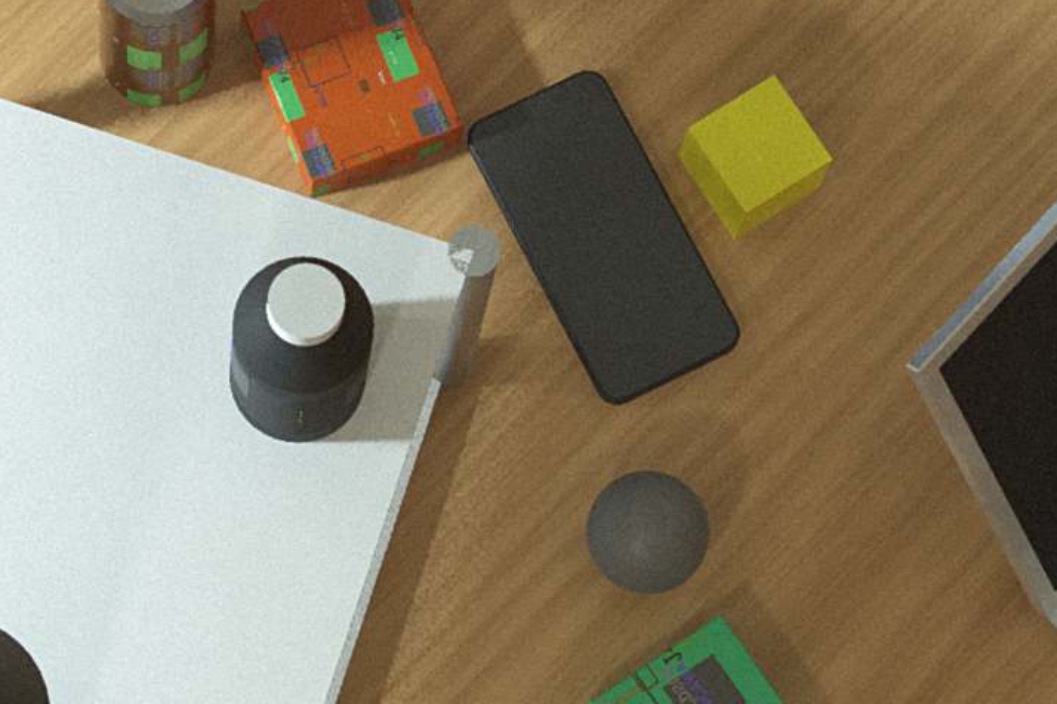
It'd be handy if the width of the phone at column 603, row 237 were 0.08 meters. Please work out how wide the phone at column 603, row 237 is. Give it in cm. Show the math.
Distance from the camera ≈ 239.0 cm
Opposite edges: (535, 272), (671, 200)
Apparent size = √((671 - 535)² + (272 - 200)²) = 154 px
Focal length ≈ 5240 px
Physical size = distance from the camera × apparent size / focal length = 239.0 × 154 / 5240 = 7.0 cm
